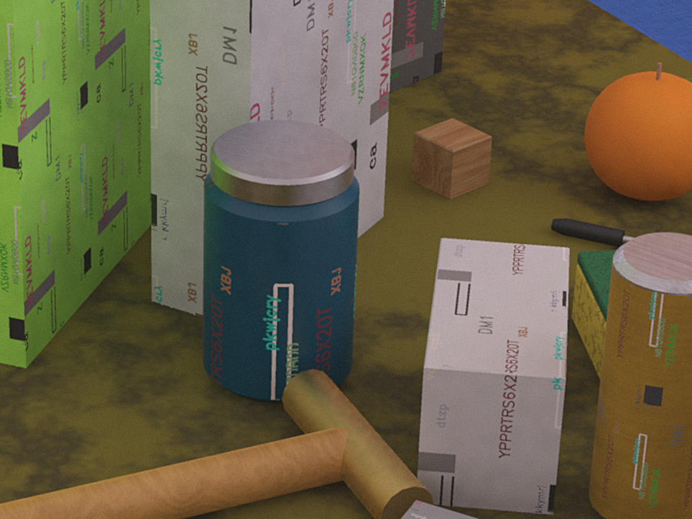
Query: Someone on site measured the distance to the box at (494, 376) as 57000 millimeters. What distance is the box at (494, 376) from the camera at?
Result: I think there's been a mix-up: it looks like 1041 millimeters, not 57000 millimeters.
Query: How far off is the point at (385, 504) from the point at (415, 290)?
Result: 236 millimeters
